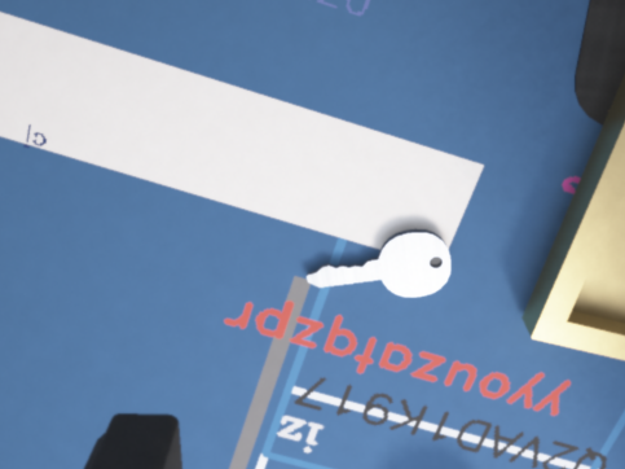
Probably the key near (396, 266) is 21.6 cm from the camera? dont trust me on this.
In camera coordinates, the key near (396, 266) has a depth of 20 cm.
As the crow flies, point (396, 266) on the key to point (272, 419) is 6.8 cm.
